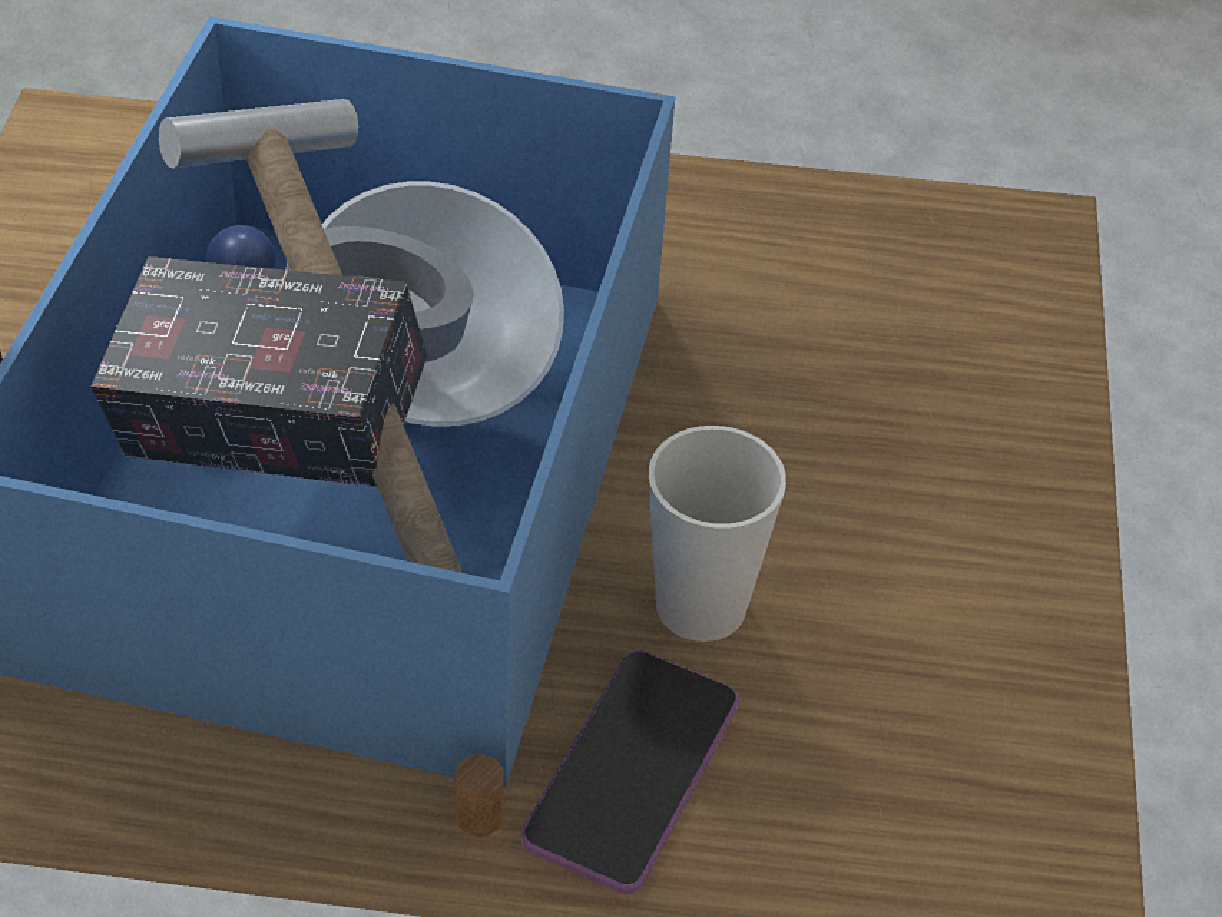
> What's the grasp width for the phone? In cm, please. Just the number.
7.1
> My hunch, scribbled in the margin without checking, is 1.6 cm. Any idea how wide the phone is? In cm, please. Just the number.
7.1
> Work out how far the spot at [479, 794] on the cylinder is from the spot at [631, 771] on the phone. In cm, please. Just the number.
9.5
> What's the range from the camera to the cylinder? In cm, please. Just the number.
110.2
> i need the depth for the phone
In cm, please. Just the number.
115.1
